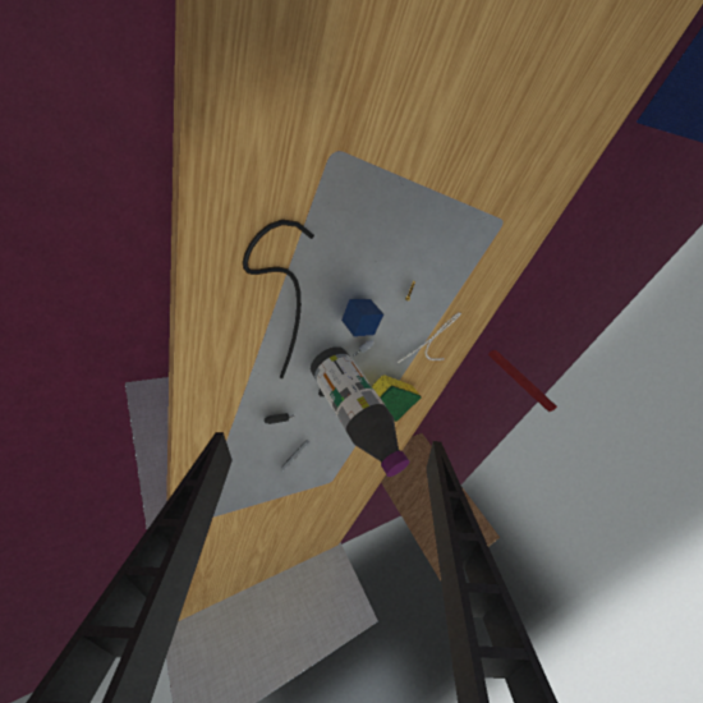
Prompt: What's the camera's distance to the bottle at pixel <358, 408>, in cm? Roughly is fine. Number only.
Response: 42

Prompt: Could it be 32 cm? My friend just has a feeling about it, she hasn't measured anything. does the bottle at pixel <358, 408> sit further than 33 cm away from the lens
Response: Yes

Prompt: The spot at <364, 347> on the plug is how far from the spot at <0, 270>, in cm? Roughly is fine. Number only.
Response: 112

